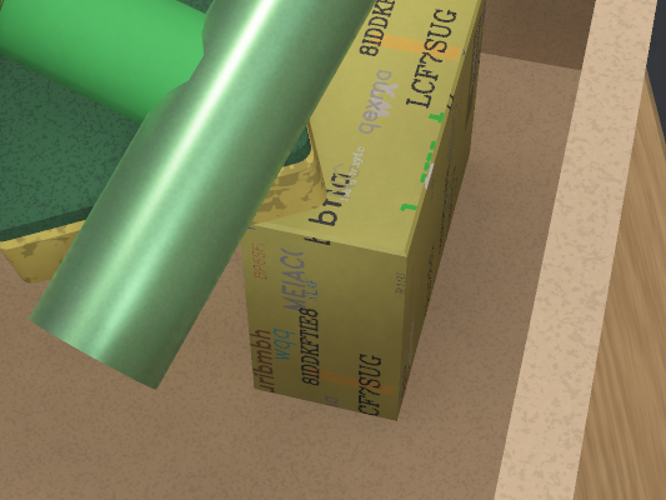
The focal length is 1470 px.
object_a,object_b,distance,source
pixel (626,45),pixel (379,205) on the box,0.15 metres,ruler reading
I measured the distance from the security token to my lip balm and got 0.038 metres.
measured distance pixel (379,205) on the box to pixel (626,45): 0.15 metres
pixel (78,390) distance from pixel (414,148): 0.145 metres
